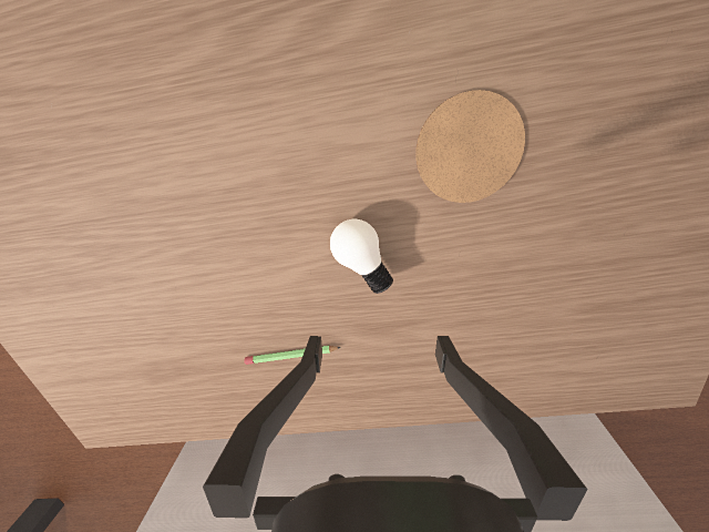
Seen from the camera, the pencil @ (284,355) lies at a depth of 40 cm.
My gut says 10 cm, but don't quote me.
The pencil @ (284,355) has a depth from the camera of 40 cm.
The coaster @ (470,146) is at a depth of 29 cm.
